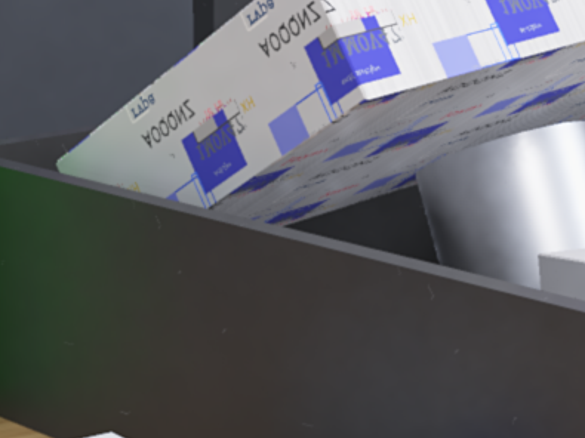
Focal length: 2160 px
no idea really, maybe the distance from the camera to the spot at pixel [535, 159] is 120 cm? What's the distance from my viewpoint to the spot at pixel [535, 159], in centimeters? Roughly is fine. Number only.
102
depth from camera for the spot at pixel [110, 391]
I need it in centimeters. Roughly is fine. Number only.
93
